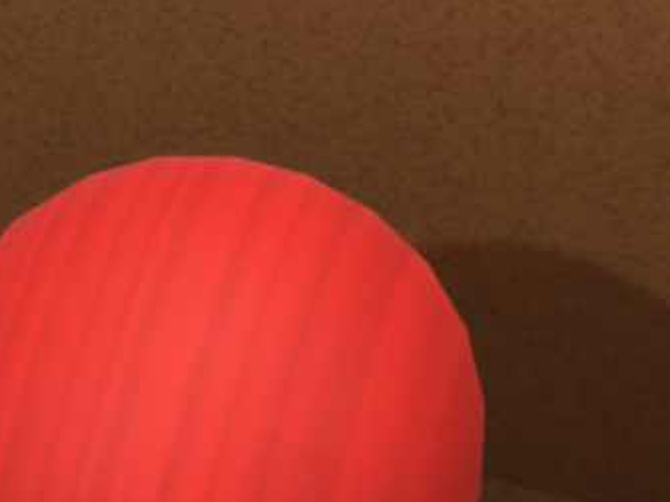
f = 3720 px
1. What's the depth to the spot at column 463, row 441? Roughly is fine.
Somewhere near 0.46 m.
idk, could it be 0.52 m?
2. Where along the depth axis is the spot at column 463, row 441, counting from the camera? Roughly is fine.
Somewhere near 0.46 m.
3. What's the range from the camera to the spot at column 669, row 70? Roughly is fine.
It's about 0.52 m away.
